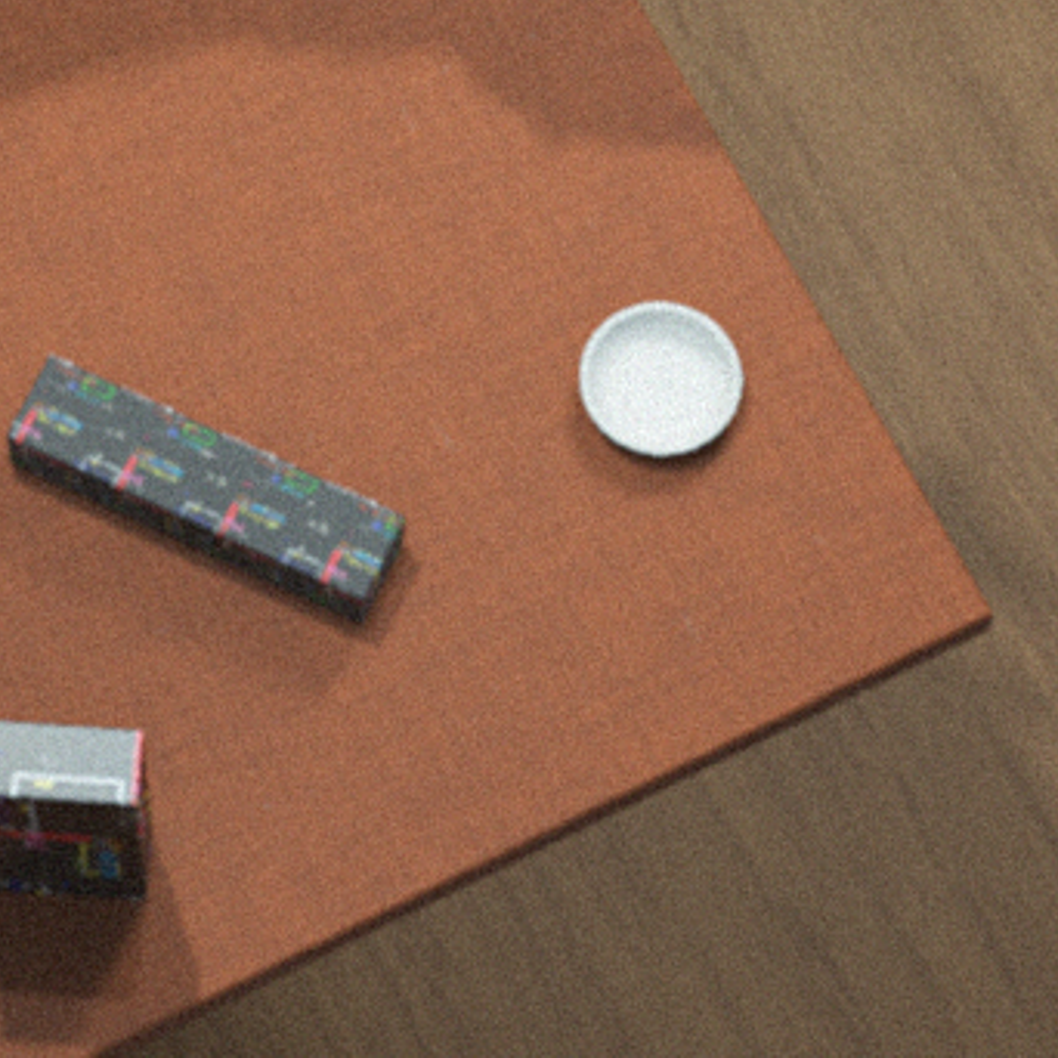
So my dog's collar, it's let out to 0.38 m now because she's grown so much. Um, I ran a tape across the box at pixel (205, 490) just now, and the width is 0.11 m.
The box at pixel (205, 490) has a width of 0.11 m.
